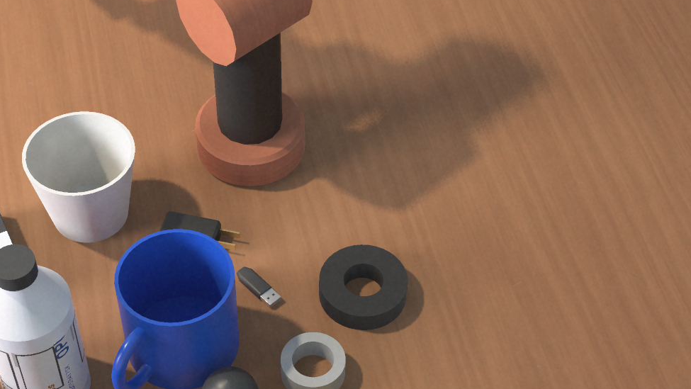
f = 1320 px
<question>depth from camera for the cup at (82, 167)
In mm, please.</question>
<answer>Somewhere near 1114 mm.</answer>
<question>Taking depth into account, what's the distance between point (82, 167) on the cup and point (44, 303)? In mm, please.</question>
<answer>Looks like 236 mm.</answer>
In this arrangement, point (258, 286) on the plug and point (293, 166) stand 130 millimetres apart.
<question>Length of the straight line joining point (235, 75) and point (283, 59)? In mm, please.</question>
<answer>182 mm</answer>
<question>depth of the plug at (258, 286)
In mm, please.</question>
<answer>The camera is 1054 mm from the plug at (258, 286).</answer>
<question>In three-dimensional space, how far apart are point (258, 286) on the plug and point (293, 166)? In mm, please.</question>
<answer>I get 130 mm.</answer>
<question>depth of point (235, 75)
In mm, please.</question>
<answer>1054 mm from the camera.</answer>
